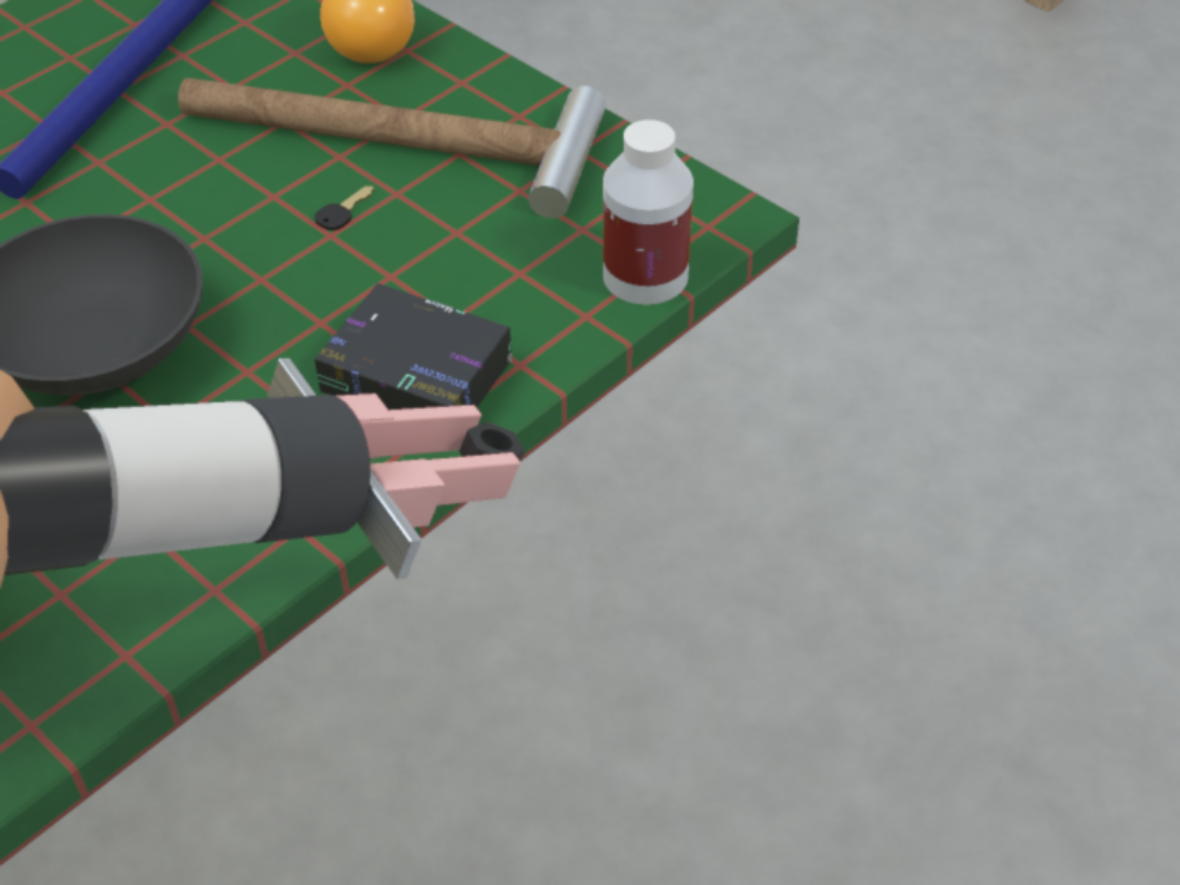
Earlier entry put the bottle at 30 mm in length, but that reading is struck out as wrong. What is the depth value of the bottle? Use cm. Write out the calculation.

Actual span ~ 11.5 cm
Edges: (648, 120), (648, 303)
Span in the image = 303 - 120 = 183 px
Focal length ~ 1670 px
Depth = focal length * actual span / span in the image = 1670 * 11.5 / 183 = 104.9 cm
